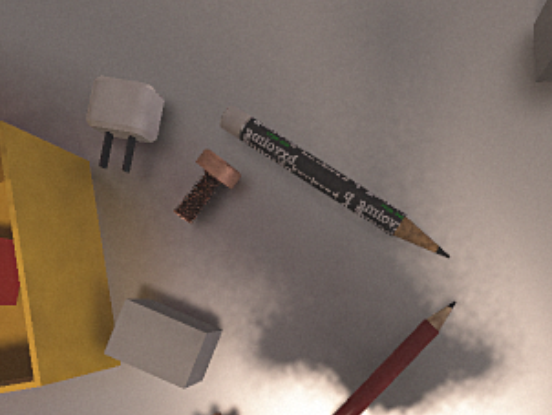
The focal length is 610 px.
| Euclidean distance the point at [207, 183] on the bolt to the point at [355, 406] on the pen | 134 mm |
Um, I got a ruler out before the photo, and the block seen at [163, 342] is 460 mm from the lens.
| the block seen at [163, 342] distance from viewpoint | 460 mm |
